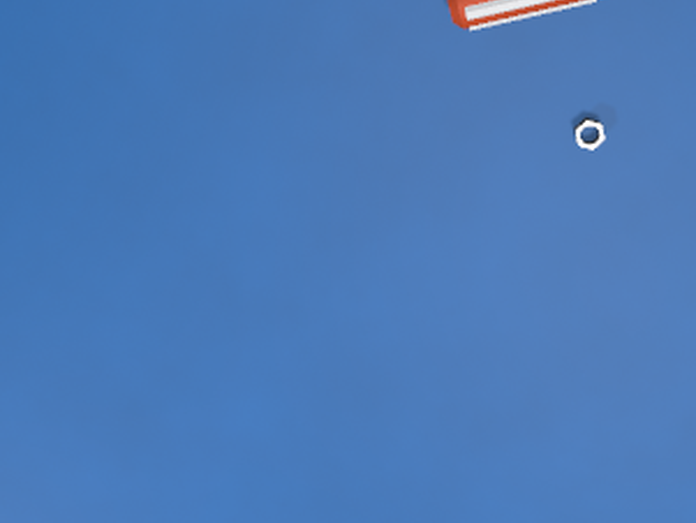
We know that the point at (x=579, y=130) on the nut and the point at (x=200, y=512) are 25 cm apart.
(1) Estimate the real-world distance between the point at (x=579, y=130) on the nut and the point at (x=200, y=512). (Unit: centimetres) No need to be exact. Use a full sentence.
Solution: Measured point to point, the point at (x=579, y=130) on the nut and the point at (x=200, y=512) are 25 cm apart.
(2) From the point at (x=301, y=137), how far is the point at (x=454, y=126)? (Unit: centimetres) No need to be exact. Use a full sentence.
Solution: The vector from the point at (x=301, y=137) to the point at (x=454, y=126) has a length of 6 cm.
